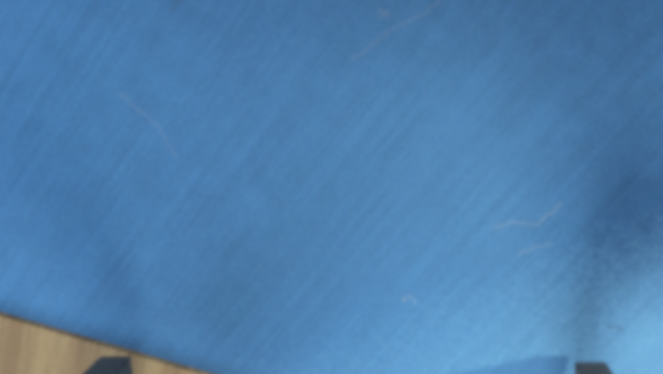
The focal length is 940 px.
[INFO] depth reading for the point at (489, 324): 161 mm.
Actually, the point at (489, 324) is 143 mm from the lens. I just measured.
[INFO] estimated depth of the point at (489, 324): 143 mm.
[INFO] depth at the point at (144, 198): 144 mm.
